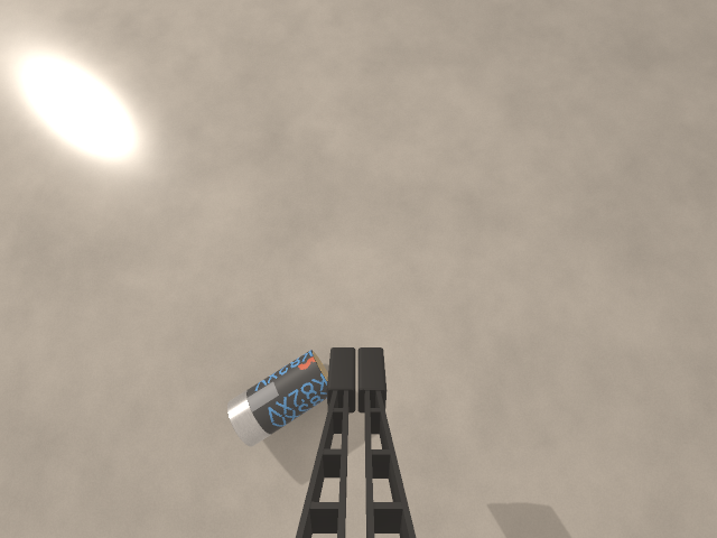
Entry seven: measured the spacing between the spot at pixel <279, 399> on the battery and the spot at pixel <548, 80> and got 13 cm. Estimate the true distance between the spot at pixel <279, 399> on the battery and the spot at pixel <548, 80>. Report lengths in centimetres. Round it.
13 cm.
